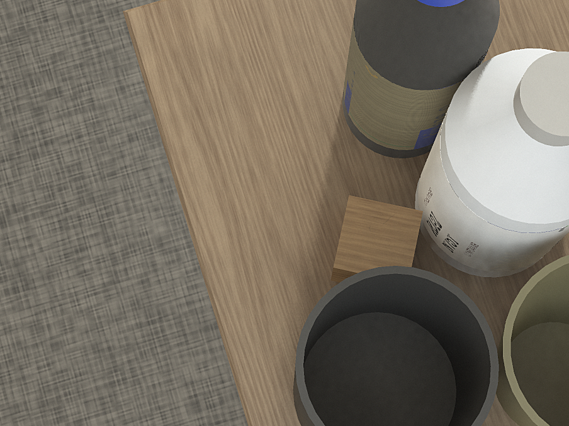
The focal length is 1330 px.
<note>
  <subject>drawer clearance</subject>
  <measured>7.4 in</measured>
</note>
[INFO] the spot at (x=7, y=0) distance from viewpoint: 57.7 in.
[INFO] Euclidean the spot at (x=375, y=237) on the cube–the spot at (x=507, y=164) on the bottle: 4.3 in.
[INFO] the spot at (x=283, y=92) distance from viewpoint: 24.6 in.
